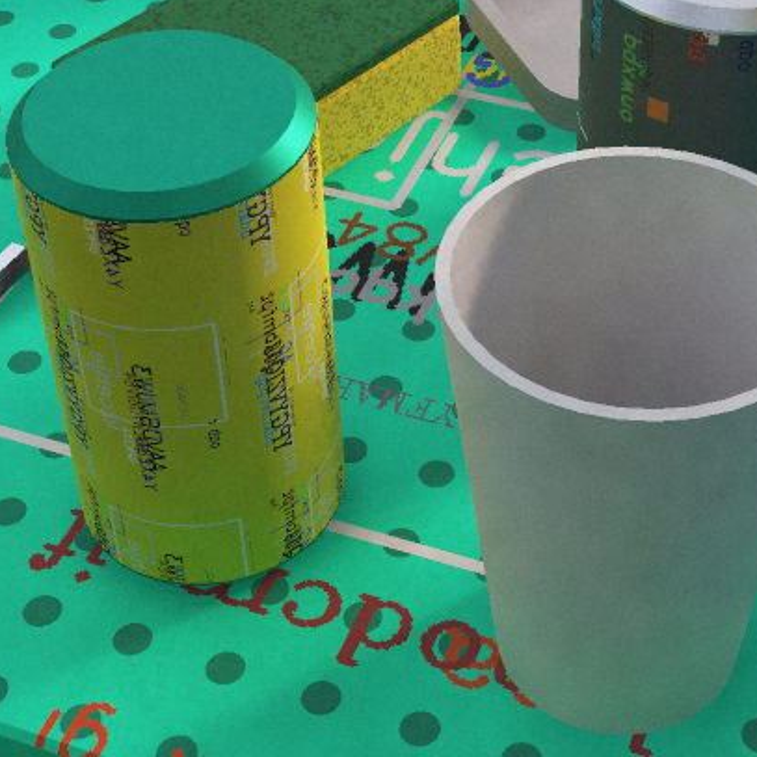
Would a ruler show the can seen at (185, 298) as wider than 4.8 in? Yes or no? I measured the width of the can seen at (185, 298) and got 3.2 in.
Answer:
no
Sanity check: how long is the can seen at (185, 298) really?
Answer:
6.8 in.
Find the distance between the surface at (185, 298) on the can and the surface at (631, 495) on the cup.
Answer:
It comes to 5.3 in.
